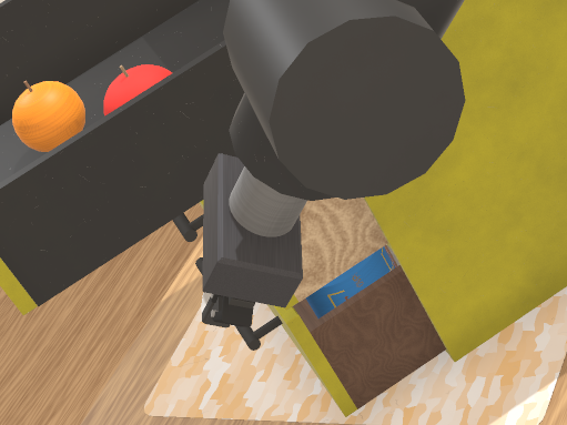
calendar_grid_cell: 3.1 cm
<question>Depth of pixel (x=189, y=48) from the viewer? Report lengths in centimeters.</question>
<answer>123.1</answer>
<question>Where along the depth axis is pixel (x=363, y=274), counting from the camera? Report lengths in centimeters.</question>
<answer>119.9</answer>
